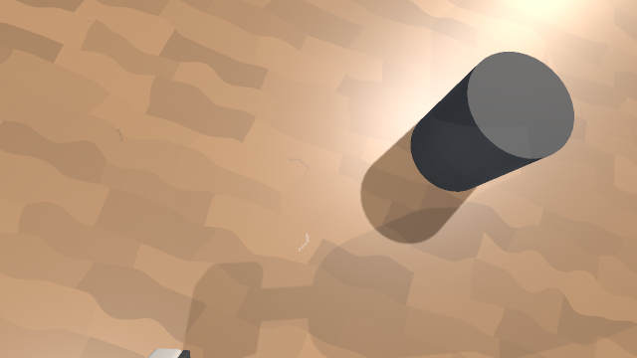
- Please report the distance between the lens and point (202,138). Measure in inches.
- 5.9in
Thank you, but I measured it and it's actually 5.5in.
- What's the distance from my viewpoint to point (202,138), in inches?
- 5.5in
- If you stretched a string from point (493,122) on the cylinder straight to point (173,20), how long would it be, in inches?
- 4.9in
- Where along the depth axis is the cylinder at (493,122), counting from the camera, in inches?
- 4.4in
